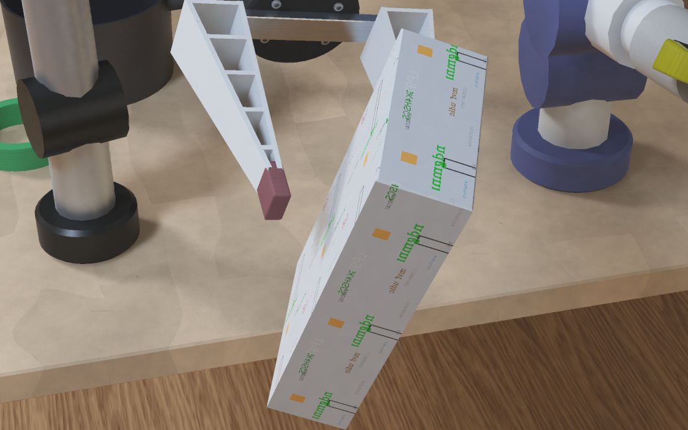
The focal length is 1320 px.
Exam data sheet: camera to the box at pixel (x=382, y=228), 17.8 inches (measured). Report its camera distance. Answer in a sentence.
The camera is separated from the box at pixel (x=382, y=228) by 17.8 inches.
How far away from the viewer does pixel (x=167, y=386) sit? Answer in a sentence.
The distance from the camera to pixel (x=167, y=386) is 64 inches.
